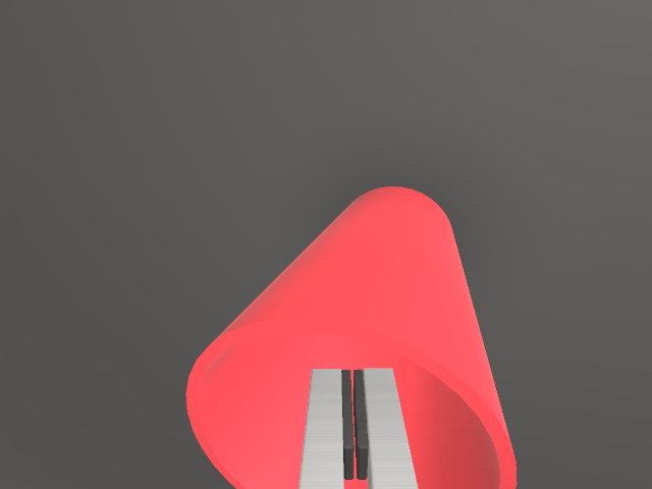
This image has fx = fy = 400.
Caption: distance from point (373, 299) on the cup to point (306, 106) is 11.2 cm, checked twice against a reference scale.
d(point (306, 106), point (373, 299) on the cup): 11.2 cm
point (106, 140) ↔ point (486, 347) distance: 21.9 cm
